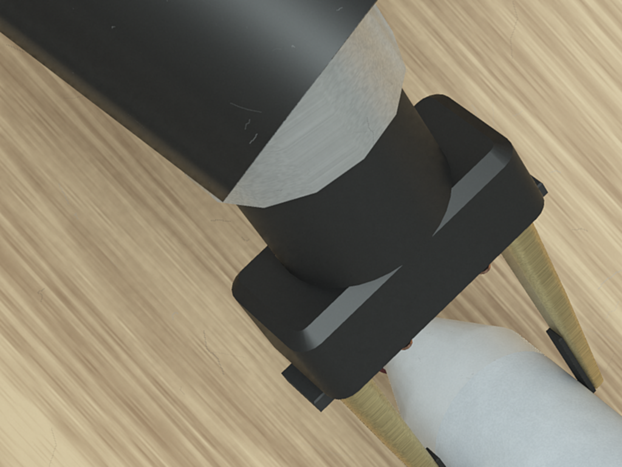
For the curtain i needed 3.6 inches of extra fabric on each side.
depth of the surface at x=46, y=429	38.4 inches
